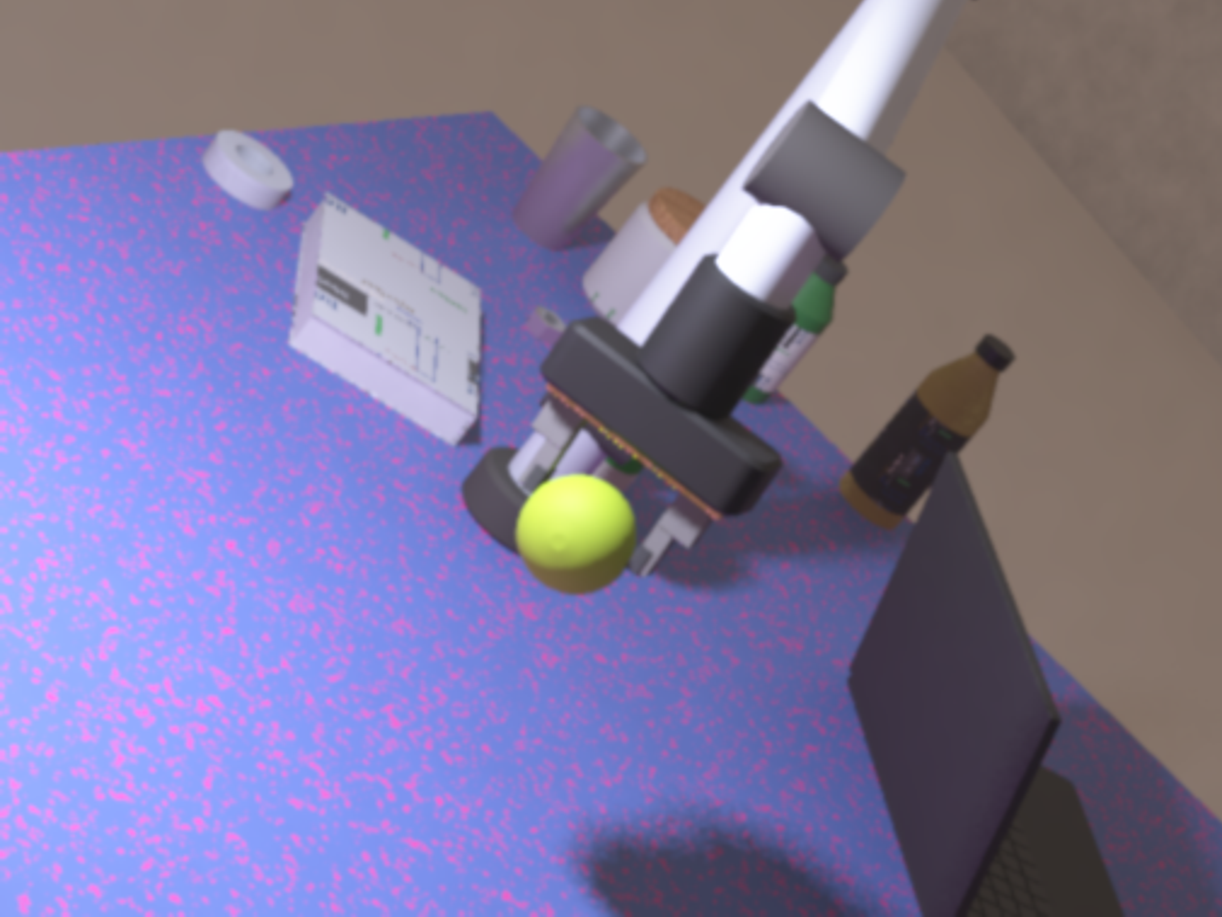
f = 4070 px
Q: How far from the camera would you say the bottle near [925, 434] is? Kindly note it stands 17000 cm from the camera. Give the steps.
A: 17000 cm can't be right, so I'll go by the picture.
True size ≈ 17.4 cm
Endpoints: (859, 513), (1003, 343)
Size in the image = √((1003 - 859)² + (513 - 343)²) = 223 px
Depth = focal length × true size / size in the image = 4070 × 17.4 / 223 = 317.6 cm
